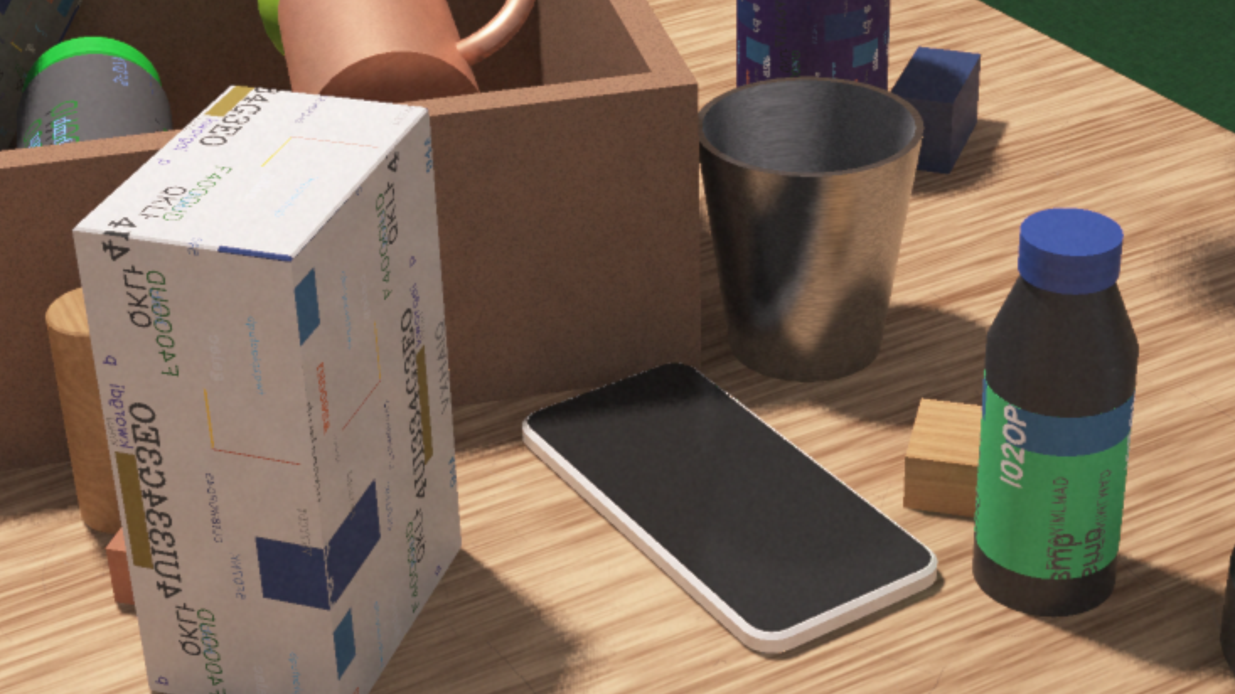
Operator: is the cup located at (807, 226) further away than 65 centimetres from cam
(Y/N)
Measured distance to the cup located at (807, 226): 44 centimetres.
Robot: N.
